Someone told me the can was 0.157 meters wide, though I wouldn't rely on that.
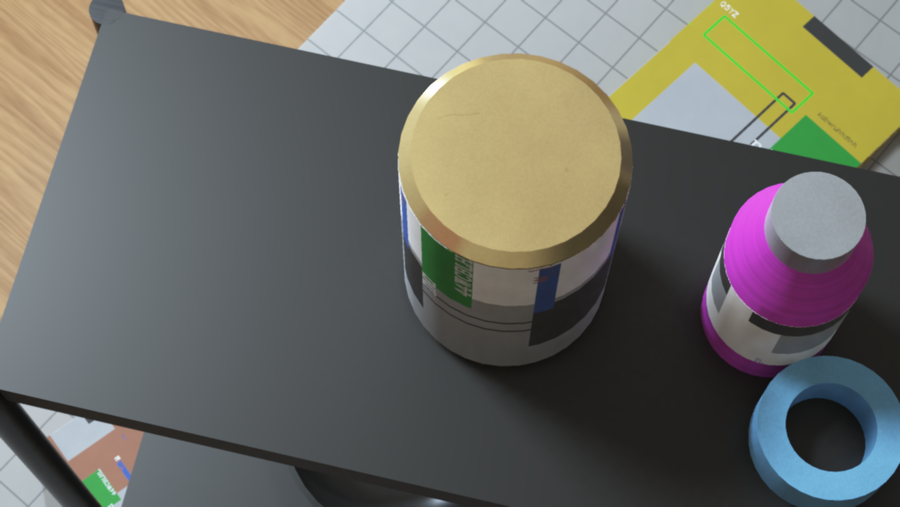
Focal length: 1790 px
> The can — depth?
About 0.554 meters.
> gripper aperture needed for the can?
About 0.071 meters.
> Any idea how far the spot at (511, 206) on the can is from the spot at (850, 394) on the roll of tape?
About 0.159 meters.
